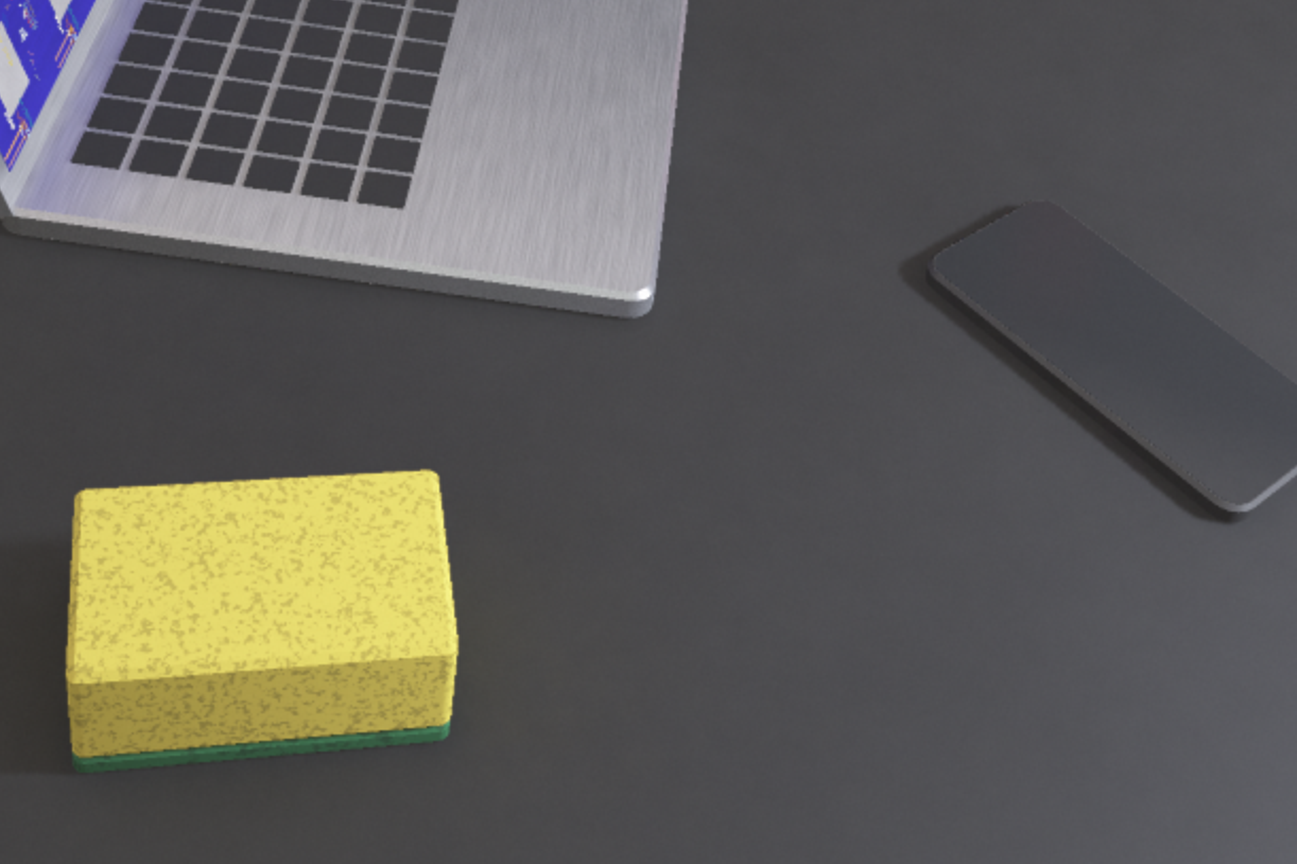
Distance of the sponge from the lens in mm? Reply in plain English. The camera is separated from the sponge by 538 mm.
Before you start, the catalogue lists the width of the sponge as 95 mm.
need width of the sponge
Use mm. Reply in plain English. The true width of the sponge is 95 mm.
